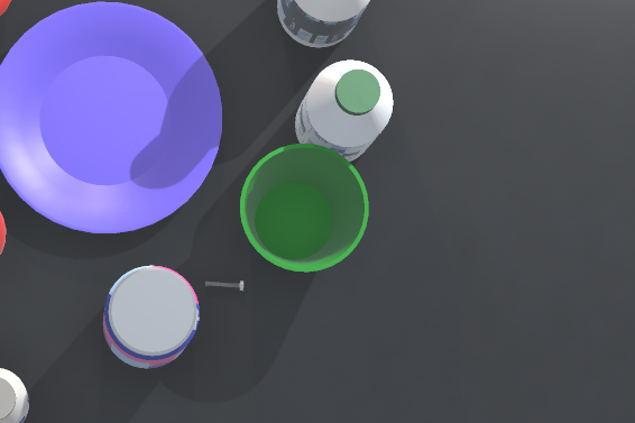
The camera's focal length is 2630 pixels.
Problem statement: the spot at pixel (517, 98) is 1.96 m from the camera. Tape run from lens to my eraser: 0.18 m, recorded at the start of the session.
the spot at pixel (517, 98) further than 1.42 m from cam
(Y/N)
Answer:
Y
